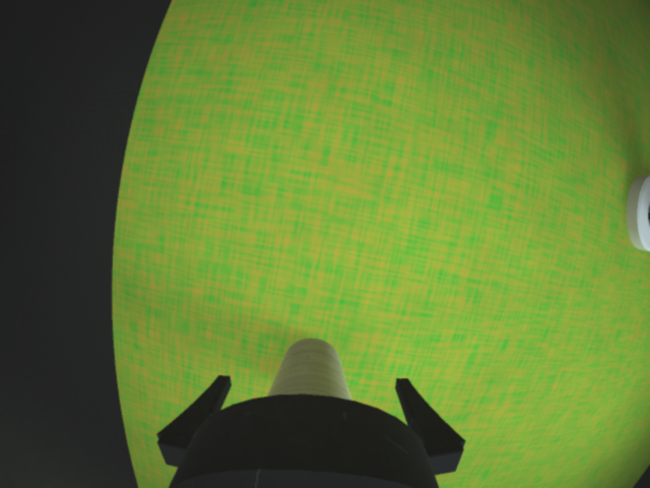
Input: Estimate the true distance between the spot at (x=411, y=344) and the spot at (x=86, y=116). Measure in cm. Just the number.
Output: 115
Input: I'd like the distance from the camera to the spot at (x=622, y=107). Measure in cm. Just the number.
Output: 21.6
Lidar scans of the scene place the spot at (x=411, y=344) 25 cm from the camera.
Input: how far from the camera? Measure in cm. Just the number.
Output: 25
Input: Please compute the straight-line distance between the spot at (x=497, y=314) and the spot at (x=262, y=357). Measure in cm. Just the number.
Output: 21.2
